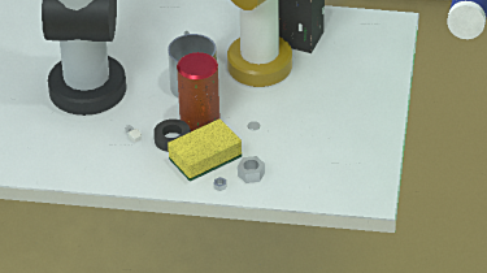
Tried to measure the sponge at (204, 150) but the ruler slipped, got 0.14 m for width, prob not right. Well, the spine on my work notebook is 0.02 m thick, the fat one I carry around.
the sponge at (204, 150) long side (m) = 0.11
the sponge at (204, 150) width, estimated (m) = 0.07
